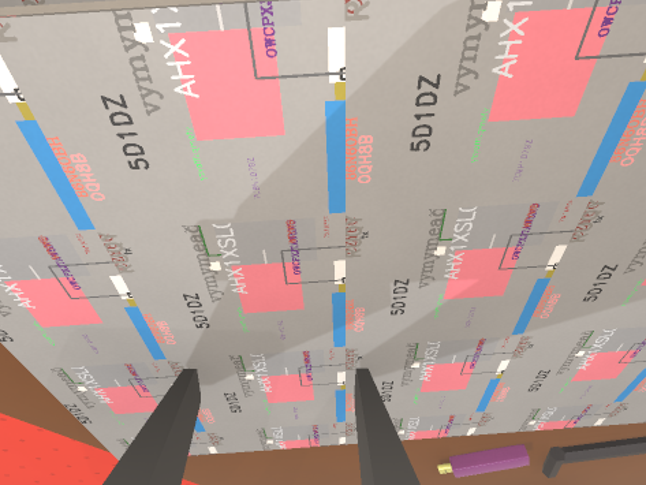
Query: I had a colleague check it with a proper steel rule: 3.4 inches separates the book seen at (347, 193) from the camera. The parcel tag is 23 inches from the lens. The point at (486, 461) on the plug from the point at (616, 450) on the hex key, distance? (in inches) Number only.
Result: 2.7
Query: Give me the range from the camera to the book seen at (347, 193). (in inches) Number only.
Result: 3.4
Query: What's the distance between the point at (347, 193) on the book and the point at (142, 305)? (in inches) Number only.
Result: 2.4
